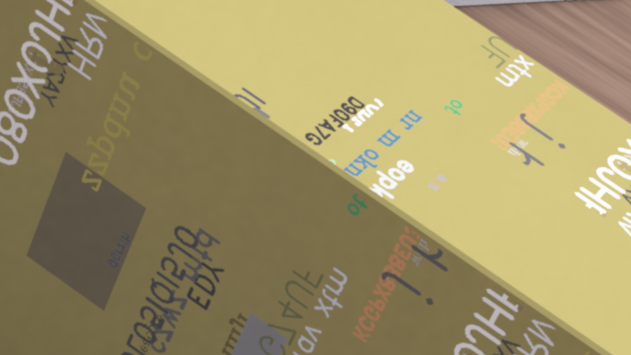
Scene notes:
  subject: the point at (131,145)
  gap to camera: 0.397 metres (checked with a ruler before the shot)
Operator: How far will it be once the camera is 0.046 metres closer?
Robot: 0.351 metres
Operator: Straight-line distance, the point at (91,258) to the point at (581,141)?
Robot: 0.072 metres
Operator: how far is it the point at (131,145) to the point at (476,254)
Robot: 0.053 metres
